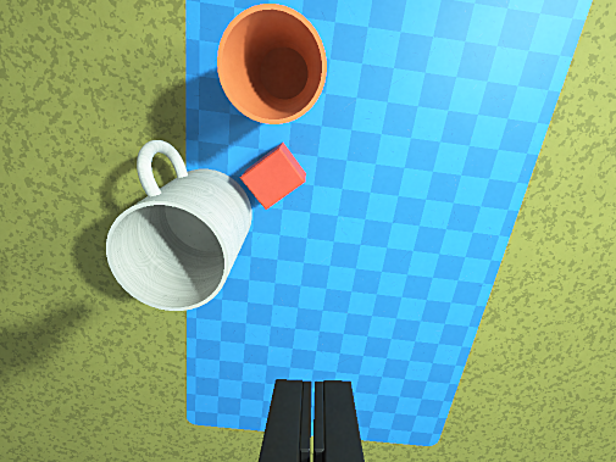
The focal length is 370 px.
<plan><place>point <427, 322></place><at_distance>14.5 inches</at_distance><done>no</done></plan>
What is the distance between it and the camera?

Approximately 16.8 inches.

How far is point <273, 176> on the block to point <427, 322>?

Approximately 9.7 inches.

